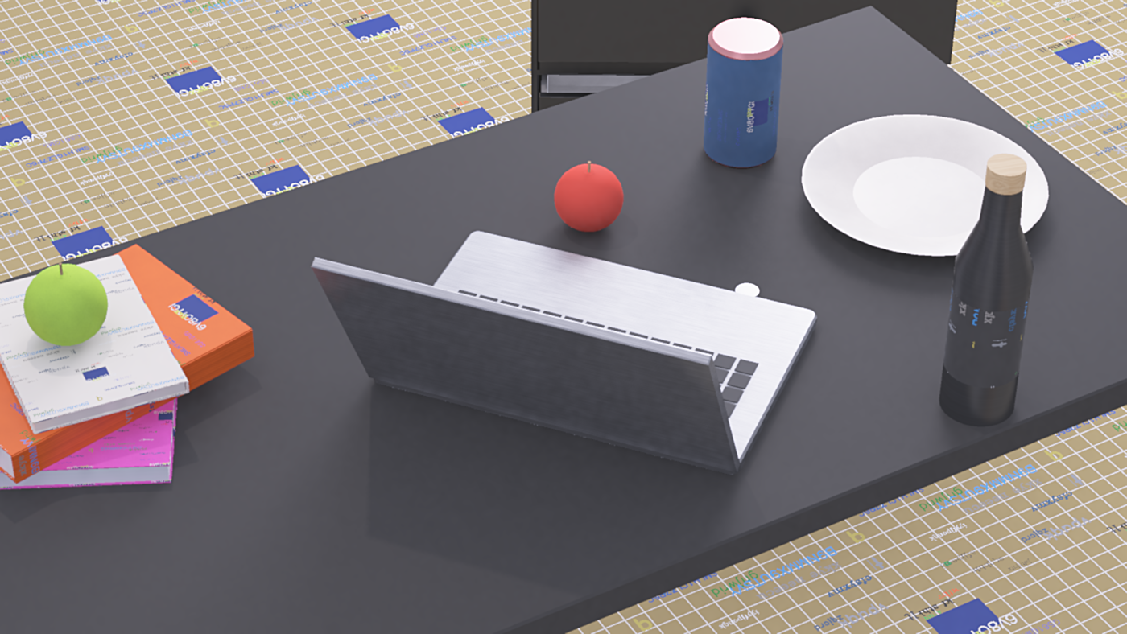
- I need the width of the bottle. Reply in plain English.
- It's about 0.2 feet across.
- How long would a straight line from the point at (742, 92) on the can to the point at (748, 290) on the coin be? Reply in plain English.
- Somewhere around 0.6 feet.
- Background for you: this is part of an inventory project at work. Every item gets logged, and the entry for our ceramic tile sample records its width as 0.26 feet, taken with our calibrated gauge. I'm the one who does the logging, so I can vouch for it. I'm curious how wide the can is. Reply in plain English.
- 0.2 feet
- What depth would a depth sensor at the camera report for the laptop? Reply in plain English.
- Somewhere near 6.5 feet.
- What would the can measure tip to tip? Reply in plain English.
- It measures roughly 0.4 feet.
